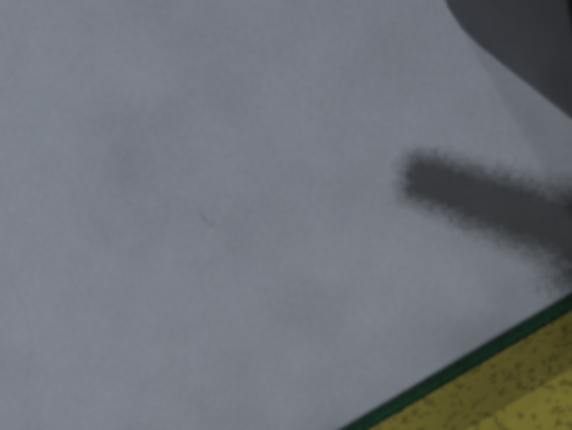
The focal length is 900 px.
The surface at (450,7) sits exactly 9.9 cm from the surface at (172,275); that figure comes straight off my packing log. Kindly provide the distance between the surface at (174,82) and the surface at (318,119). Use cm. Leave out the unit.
3.8
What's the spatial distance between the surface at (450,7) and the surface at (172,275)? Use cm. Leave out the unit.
9.9
